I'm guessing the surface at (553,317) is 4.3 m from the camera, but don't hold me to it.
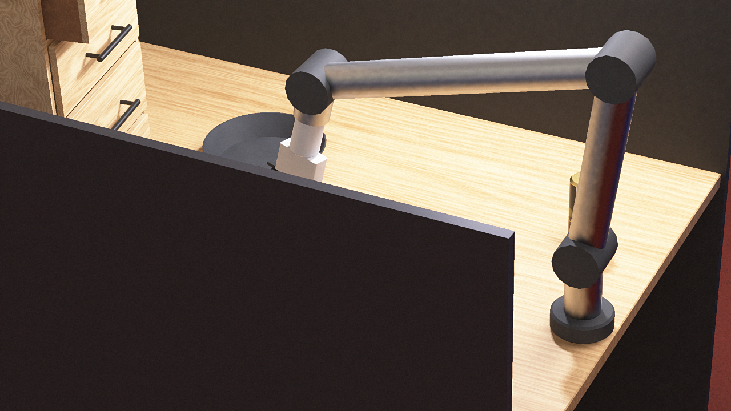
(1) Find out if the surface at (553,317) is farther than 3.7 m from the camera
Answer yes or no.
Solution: No
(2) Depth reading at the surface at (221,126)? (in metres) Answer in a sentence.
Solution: The surface at (221,126) is at a depth of 3.6 m.
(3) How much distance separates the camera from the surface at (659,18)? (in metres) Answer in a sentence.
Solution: The surface at (659,18) sits 3.4 m from the camera.
